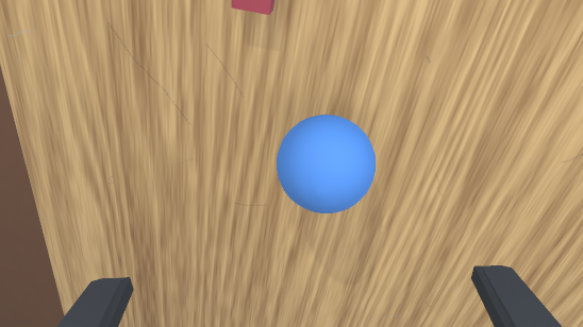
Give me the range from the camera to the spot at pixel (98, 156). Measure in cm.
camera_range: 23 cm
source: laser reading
23
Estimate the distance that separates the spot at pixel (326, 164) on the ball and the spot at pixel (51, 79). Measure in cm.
14
